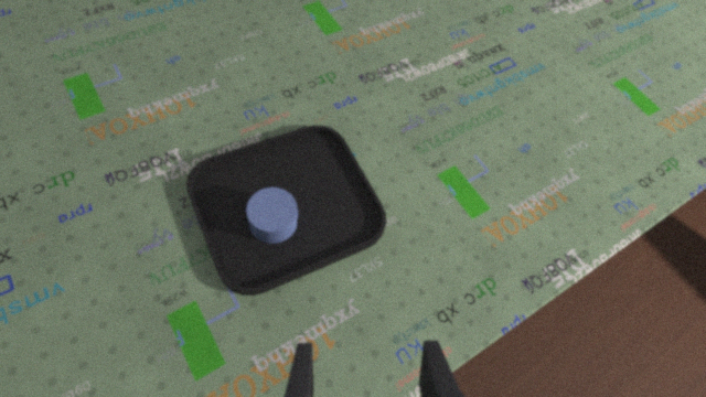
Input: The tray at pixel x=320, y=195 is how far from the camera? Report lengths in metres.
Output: Somewhere near 0.448 meters.
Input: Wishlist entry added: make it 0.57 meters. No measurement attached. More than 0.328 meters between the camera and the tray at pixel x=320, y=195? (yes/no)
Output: yes
